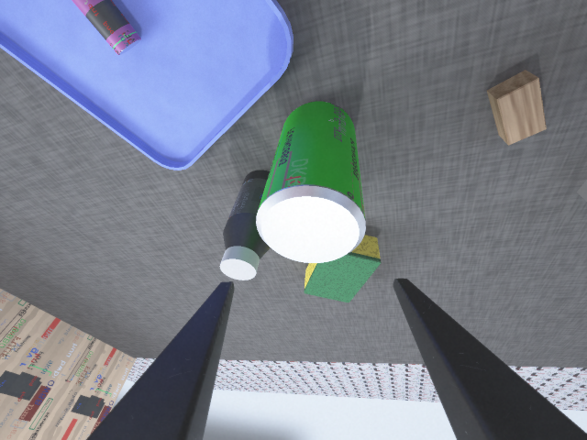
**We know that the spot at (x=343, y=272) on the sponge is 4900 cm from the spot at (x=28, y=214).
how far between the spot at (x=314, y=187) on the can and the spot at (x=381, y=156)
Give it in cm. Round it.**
approximately 14 cm

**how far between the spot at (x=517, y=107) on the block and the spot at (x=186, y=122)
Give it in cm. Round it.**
approximately 27 cm

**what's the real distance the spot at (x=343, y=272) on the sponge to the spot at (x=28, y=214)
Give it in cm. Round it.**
About 45 cm, going by the photo. Is 4900 cm a typo?

